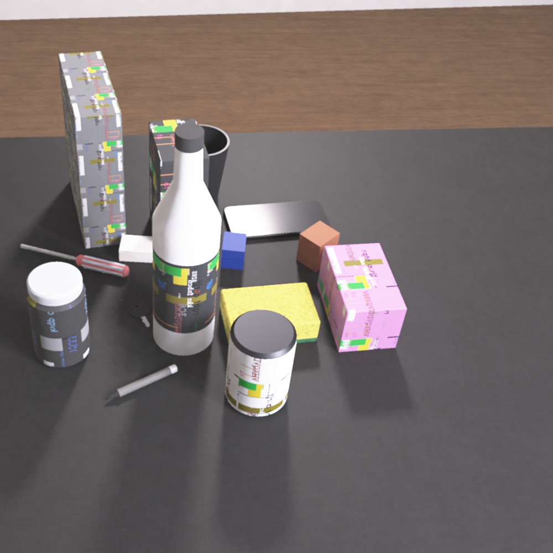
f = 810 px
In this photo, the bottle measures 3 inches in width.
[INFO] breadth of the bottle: 3 inches
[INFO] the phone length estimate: 6 inches
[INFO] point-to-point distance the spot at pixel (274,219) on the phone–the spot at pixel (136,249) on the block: 9 inches
